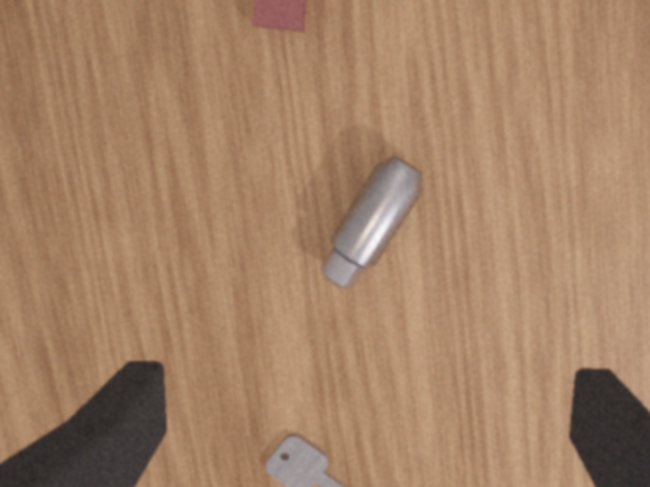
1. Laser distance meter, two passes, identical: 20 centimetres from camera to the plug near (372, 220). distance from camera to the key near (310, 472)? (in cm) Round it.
24 centimetres
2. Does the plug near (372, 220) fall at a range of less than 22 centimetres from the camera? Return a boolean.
true
